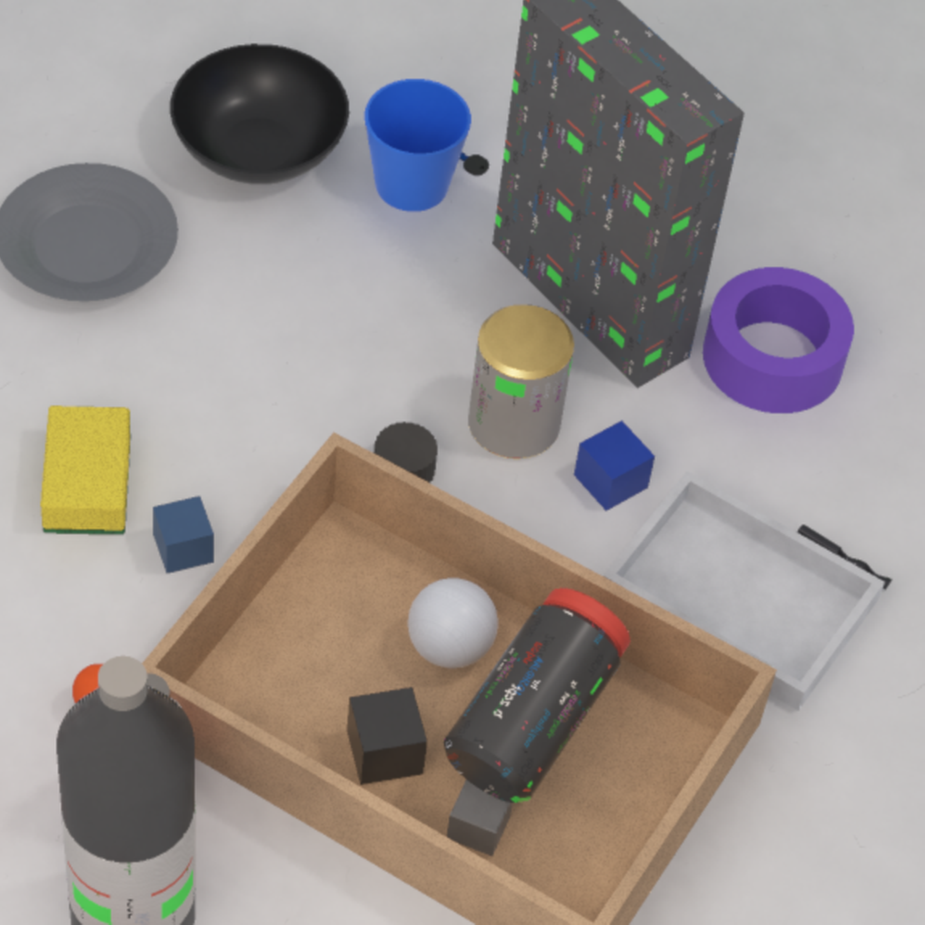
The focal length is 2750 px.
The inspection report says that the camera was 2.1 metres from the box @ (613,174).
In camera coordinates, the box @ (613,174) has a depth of 2.1 metres.
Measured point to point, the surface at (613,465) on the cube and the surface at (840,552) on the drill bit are 0.2 metres apart.
